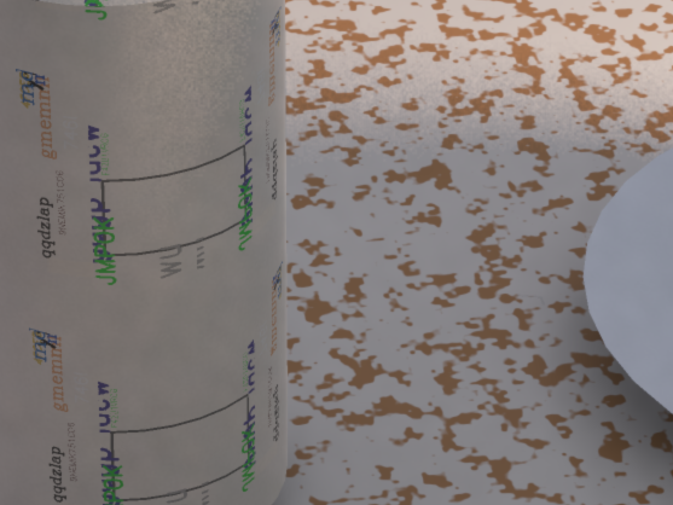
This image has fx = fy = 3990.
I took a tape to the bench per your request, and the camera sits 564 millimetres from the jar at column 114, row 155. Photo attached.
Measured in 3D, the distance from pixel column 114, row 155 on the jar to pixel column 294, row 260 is 121 millimetres.
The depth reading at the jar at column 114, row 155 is 564 millimetres.
